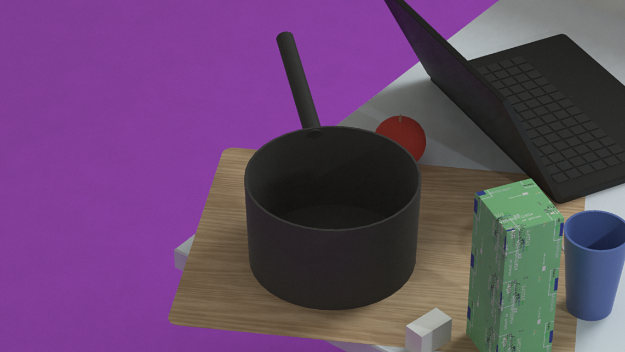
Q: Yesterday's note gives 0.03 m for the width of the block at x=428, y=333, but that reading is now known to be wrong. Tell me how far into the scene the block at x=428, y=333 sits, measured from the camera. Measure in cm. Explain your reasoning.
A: Real size ≈ 4.0 cm
Edge pixels: (419, 318), (438, 348)
Size in pixels = sqrt((438 - 419)^2 + (348 - 318)^2) = 36 px
Focal length ≈ 1920 px
Depth = focal length * real size / size in pixels = 1920 * 4.0 / 36 = 213.3 cm
